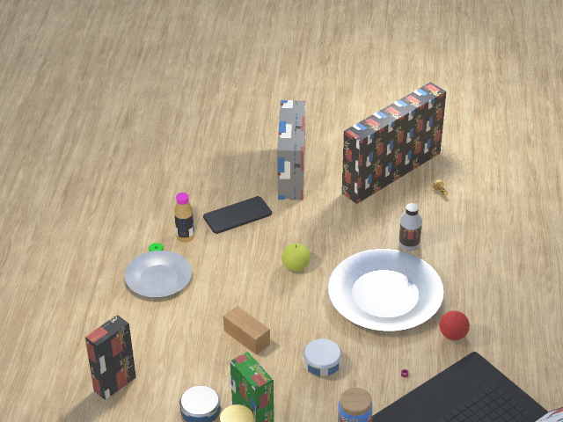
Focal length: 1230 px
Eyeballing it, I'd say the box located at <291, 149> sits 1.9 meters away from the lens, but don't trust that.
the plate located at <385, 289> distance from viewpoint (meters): 2.9
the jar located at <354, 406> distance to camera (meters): 2.4
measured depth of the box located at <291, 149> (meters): 3
